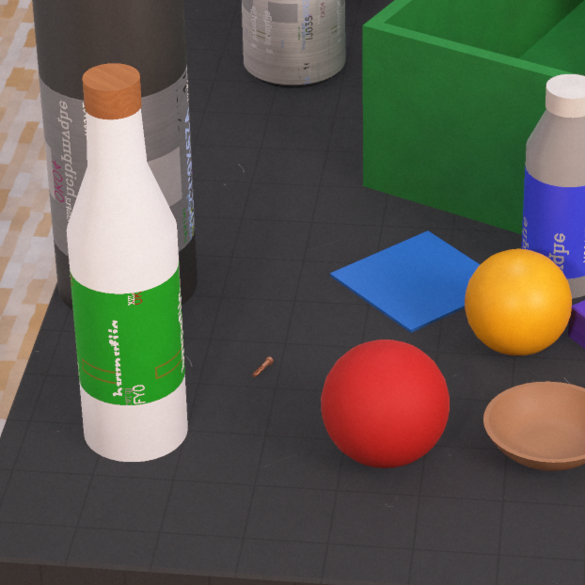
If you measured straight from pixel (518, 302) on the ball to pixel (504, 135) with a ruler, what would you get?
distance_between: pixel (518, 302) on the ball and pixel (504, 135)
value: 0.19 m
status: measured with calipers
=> 0.19 m
